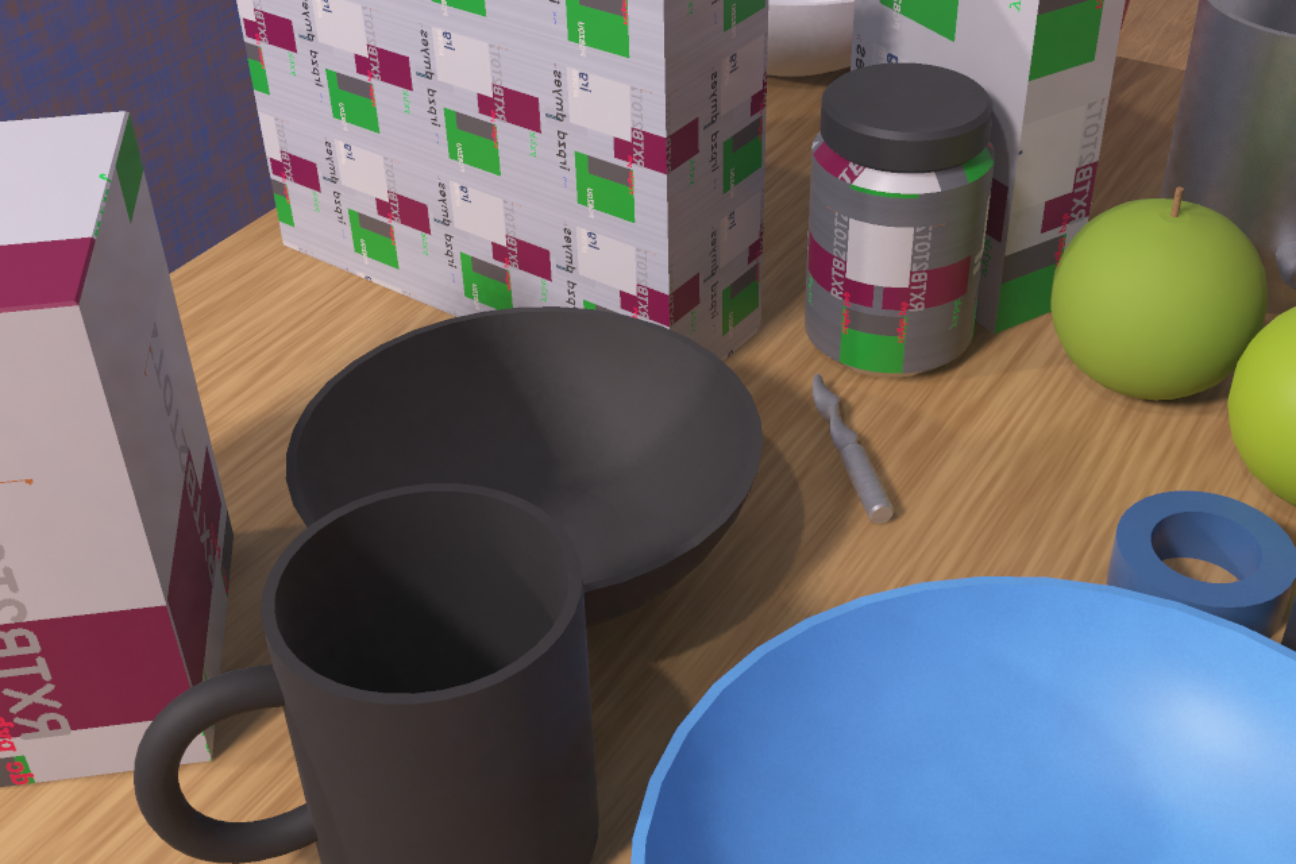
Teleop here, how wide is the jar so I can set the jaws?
0.061 m
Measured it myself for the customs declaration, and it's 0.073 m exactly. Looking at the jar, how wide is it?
0.073 m
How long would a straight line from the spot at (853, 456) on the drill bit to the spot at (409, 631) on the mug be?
0.211 m
